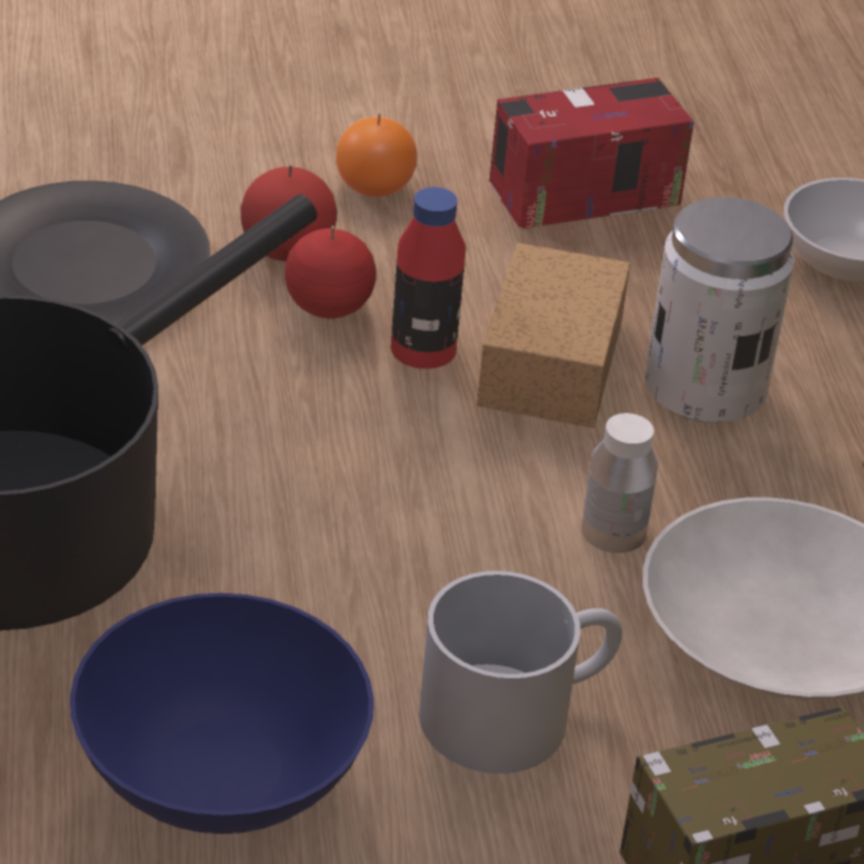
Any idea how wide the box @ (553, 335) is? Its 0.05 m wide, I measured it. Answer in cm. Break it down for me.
Actual span = 5.0 cm, as given
No estimate is needed, so the answer is 5.0 cm.
